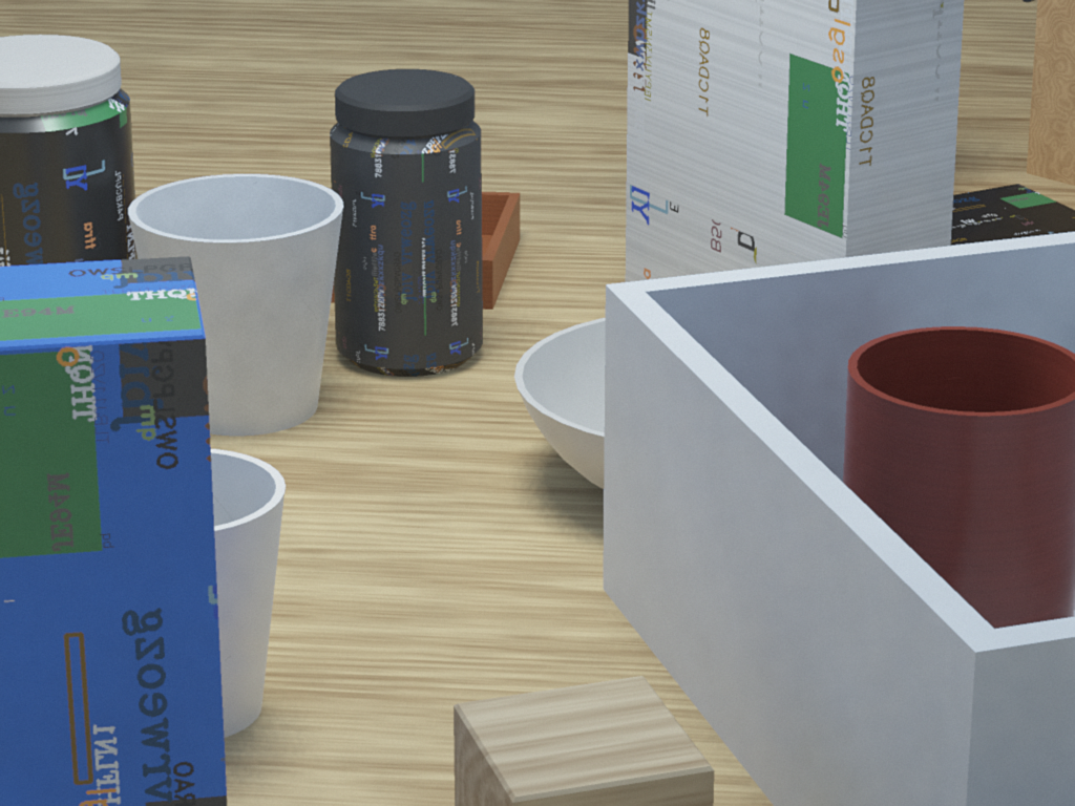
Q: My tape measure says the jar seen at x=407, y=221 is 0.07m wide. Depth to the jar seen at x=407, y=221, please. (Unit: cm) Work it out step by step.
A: Actual span = 7.0 cm, as given
Edges: (341, 223), (480, 221)
Span in pixels = √((480 − 341)² + (223 − 221)²) = 139 px
Focal length ≈ 2970 px
Distance = focal length × actual span / span in pixels = 2970 × 7.0 / 139 = 149.6 cm
